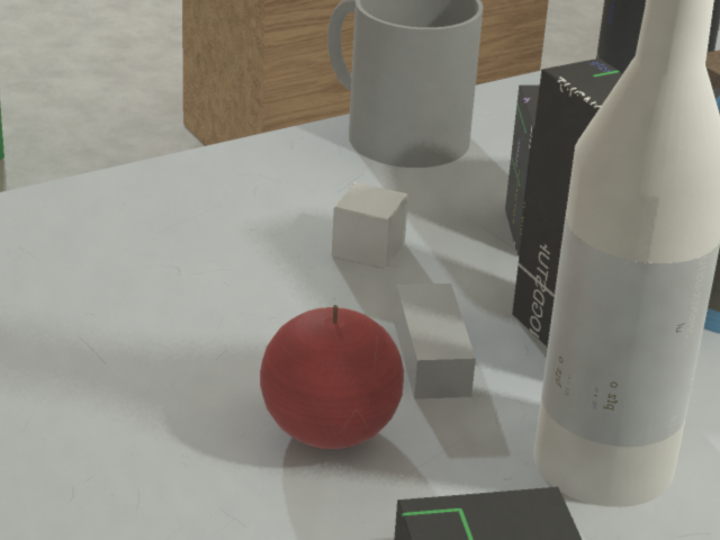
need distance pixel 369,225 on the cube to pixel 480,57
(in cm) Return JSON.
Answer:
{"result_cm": 143.4}
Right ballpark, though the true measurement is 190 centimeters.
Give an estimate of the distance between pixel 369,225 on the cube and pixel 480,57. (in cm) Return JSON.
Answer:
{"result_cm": 190}
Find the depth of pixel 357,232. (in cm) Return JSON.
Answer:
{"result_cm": 136.3}
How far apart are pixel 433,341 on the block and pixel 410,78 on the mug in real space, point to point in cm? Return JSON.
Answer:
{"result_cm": 34.7}
